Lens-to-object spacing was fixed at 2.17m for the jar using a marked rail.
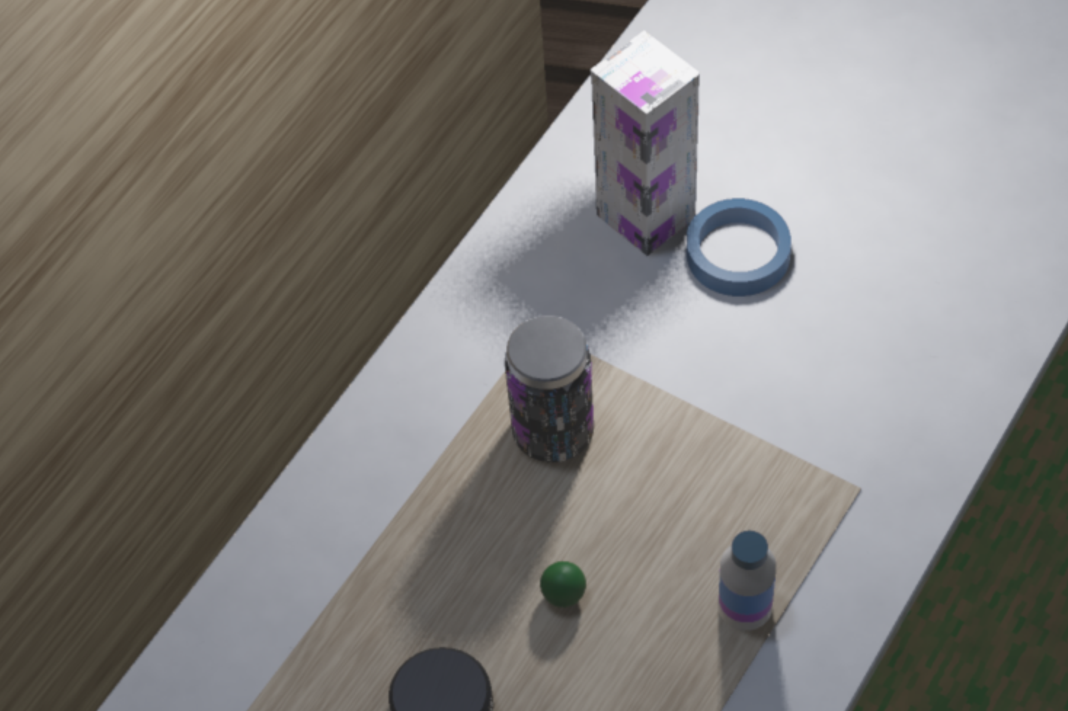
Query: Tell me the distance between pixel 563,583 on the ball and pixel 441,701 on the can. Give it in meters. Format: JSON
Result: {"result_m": 0.18}
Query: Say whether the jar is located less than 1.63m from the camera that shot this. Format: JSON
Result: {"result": false}
